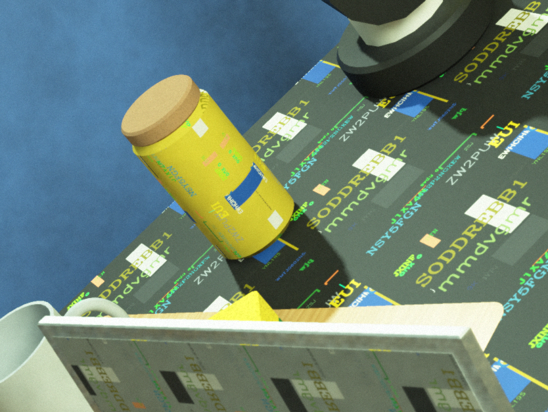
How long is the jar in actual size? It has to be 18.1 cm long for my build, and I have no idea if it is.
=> That's around 15.3 cm.
